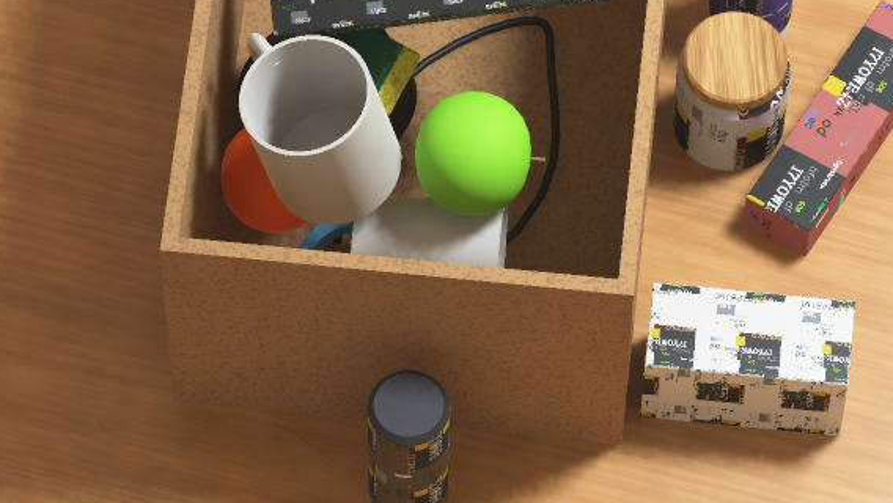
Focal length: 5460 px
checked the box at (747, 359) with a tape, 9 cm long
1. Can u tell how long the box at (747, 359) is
9 cm
